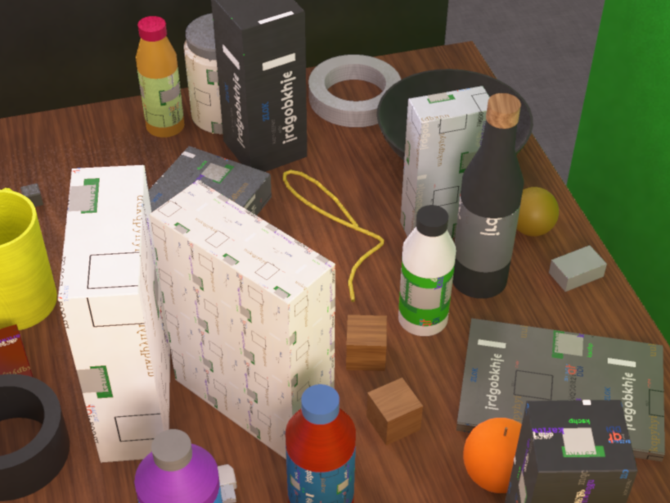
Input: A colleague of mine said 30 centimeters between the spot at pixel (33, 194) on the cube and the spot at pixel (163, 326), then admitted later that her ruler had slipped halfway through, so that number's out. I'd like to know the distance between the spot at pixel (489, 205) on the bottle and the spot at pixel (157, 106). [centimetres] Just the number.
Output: 44.3
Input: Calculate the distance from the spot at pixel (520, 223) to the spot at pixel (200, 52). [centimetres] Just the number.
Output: 40.3
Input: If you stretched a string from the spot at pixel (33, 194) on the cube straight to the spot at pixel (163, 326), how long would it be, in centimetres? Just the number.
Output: 28.5
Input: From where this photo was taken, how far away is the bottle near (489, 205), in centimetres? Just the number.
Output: 106.4
